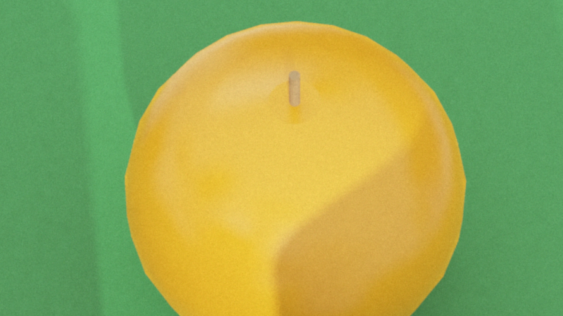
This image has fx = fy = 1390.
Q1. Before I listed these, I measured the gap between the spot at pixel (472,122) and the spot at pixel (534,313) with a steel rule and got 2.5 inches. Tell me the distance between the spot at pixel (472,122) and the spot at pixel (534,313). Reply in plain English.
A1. The 3D distance between the spot at pixel (472,122) and the spot at pixel (534,313) comes to 2.5 inches.

